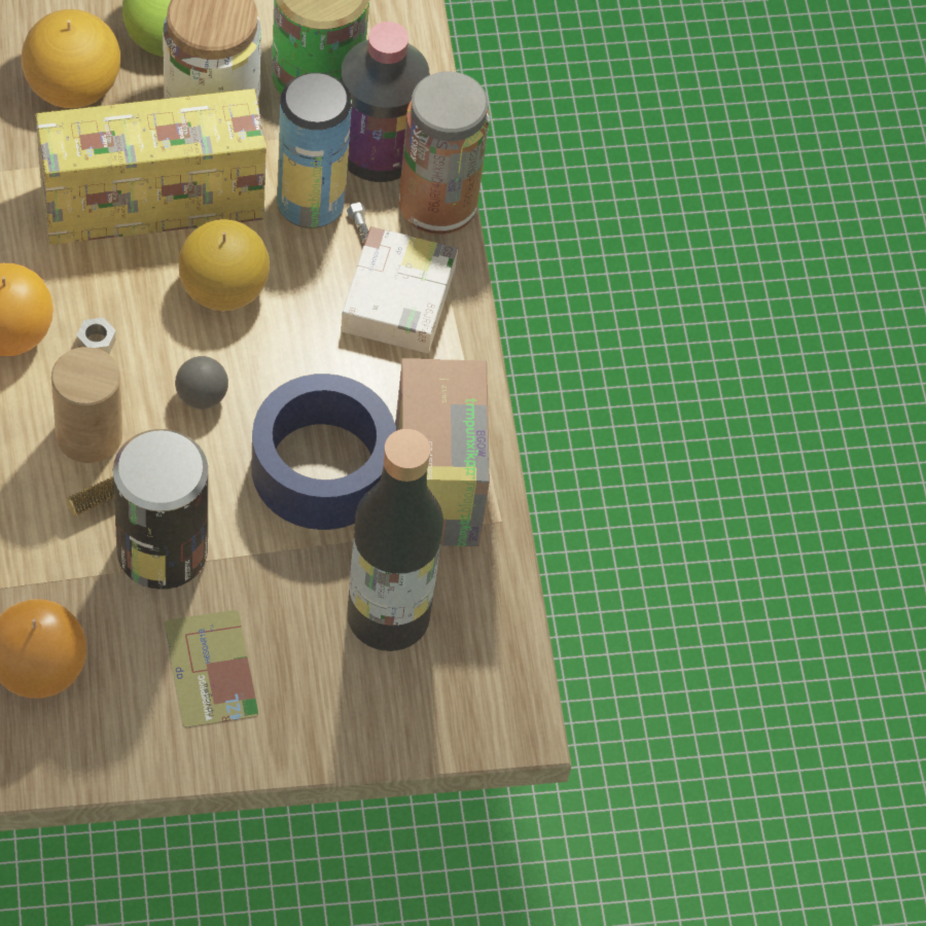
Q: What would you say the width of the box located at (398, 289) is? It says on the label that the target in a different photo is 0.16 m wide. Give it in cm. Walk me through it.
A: Distance from the camera ≈ 230.0 cm
Endpoints: (352, 277), (444, 301)
Span in the image = √((444 − 352)² + (301 − 277)²) = 95 px
Focal length ≈ 3040 px
Real span = distance from the camera × span in the image ÷ focal length = 230.0 × 95 ÷ 3040 = 7.2 cm
